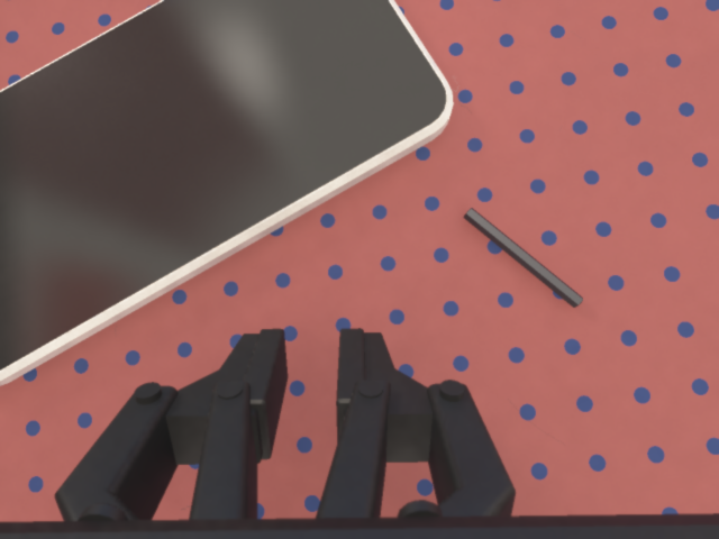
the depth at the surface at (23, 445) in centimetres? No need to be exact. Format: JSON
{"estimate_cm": 12}
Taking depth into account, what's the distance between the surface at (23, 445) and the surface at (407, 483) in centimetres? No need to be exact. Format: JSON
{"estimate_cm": 11}
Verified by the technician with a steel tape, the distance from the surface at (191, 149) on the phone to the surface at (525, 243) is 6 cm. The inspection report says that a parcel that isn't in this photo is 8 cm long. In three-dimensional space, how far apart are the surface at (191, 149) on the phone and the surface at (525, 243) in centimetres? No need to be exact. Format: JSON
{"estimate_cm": 6}
